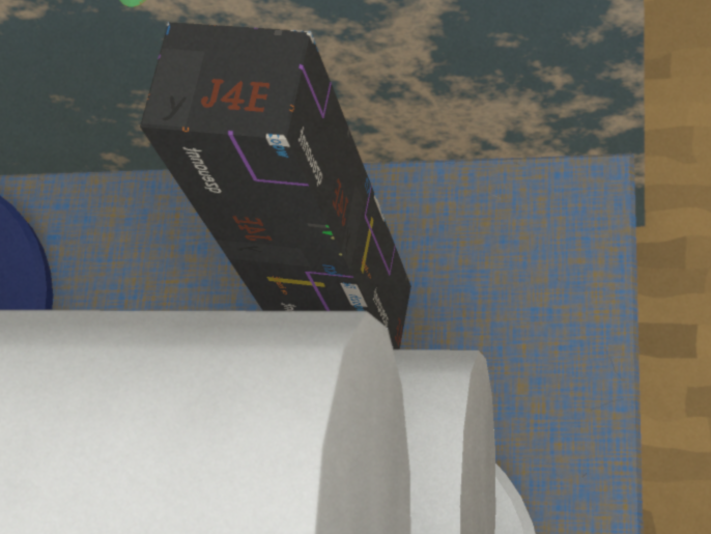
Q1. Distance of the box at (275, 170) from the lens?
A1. Somewhere near 17.4 inches.

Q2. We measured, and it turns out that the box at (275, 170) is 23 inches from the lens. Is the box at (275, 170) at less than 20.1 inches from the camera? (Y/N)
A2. N

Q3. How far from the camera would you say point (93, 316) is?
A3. It's 13.7 inches away.

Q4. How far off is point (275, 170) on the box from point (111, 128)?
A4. Straight line: 43.4 inches.

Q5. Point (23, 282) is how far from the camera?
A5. 33.2 inches from the camera.

